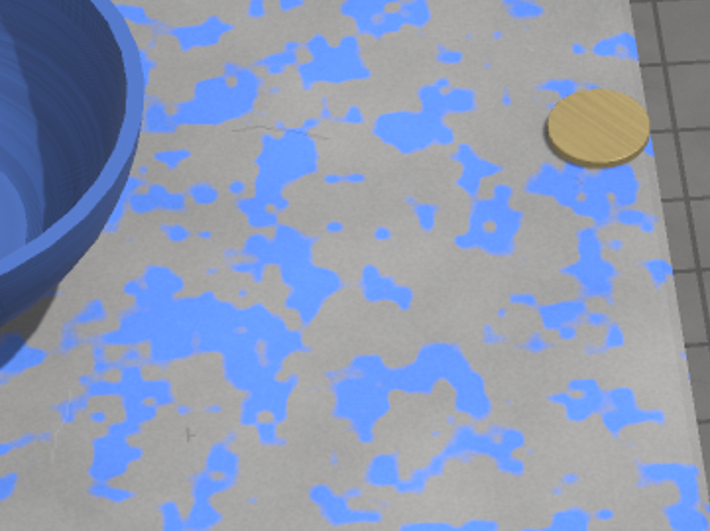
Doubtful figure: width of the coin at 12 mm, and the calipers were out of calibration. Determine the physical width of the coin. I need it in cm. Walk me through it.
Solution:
Depth ≈ 71.4 cm
Endpoints: (547, 128), (650, 128)
Size in pixels = 650 - 547 = 103 px
Focal length ≈ 3870 px
True size = depth · size in pixels / focal length = 71.4 · 103 / 3870 = 1.9 cm
